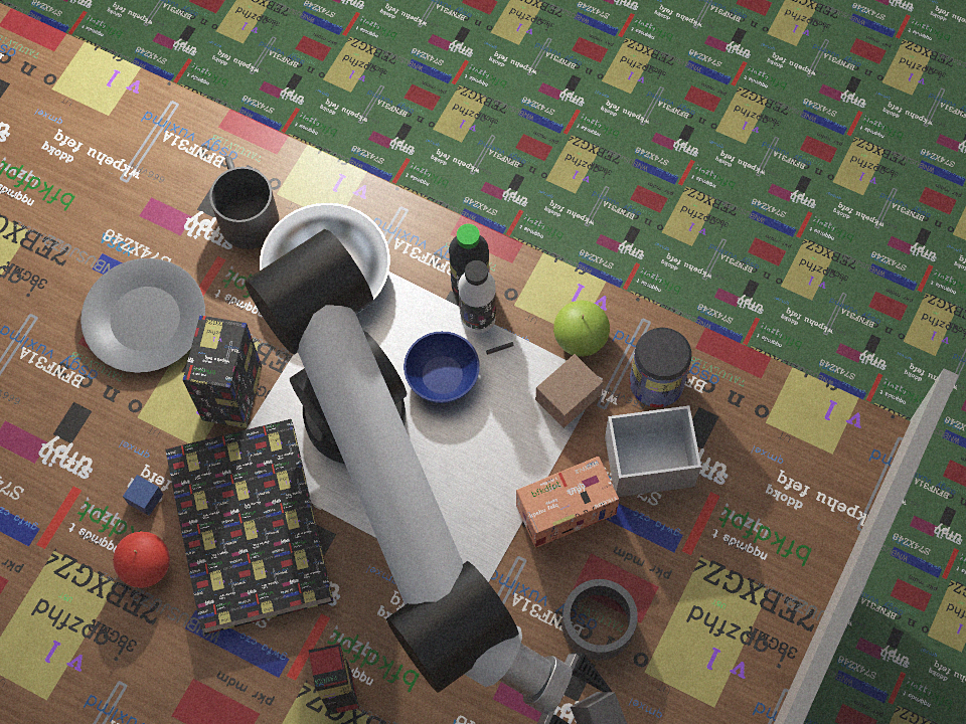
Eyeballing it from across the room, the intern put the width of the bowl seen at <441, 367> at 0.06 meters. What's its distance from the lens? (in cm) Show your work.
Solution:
Actual span ≈ 10.2 cm
Opposite edges: (404, 367), (479, 367)
Span in the image = 479 − 404 = 75 px
Focal length ≈ 1730 px
Distance from the camera = focal length × actual span ÷ span in the image = 1730 × 10.2 ÷ 75 = 235.3 cm
